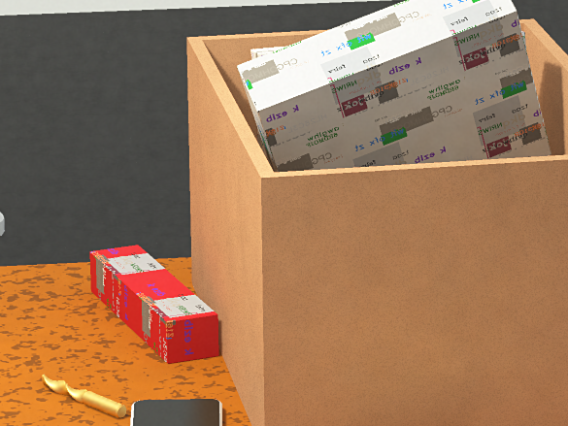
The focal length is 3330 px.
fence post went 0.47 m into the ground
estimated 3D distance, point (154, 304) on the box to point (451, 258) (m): 0.34
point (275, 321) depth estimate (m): 2.46
